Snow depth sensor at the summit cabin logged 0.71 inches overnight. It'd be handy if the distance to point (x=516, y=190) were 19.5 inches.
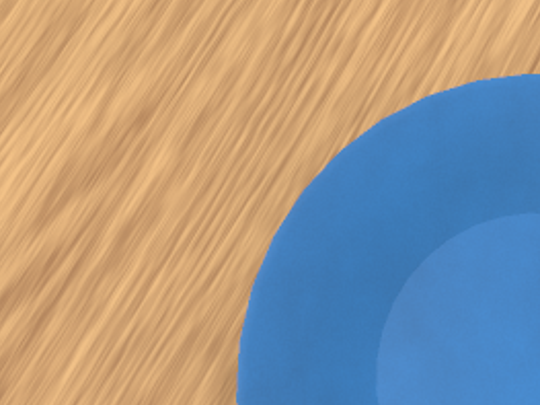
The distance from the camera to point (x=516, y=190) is 10.5 inches.
